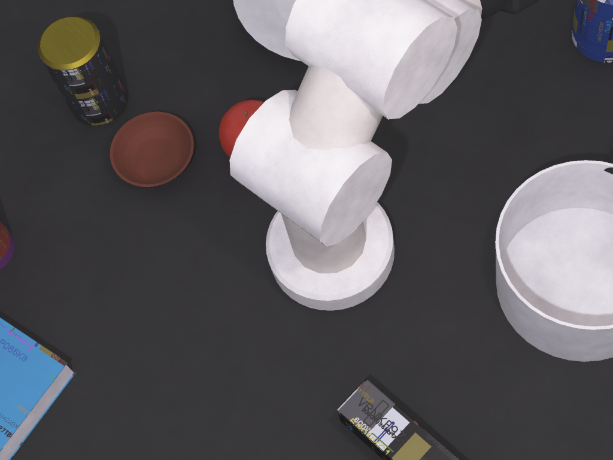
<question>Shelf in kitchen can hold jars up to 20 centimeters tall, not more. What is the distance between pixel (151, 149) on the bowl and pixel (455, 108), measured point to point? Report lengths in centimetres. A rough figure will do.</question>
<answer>33 centimeters</answer>
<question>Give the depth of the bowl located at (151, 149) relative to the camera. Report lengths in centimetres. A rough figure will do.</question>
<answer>130 centimeters</answer>
